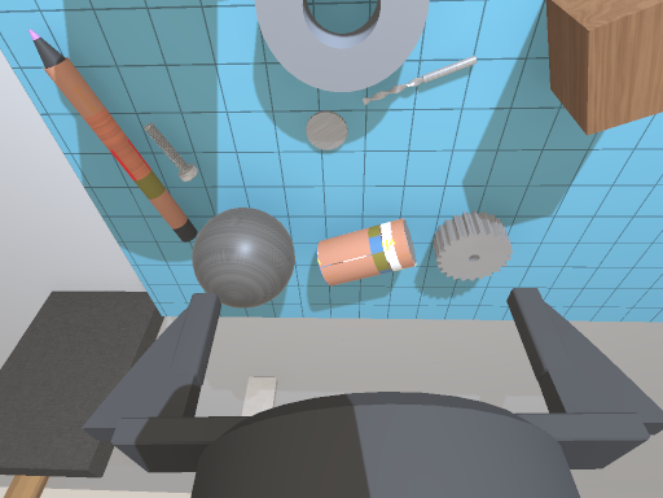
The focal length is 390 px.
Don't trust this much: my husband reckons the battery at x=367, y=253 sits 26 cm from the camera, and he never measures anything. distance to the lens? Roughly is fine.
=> 25 cm
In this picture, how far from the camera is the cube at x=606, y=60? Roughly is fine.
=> 15 cm
